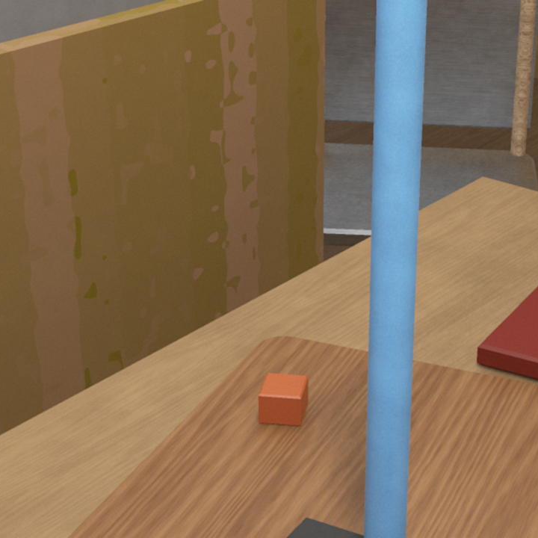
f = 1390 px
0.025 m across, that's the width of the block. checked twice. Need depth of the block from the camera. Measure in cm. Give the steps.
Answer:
True size = 2.5 cm, as given
Edge pixels: (258, 397), (307, 401)
Size in pixels = sqrt((307 - 258)^2 + (401 - 397)^2) = 49 px
Distance from the camera = focal length * true size / size in pixels = 1390 * 2.5 / 49 = 70.9 cm
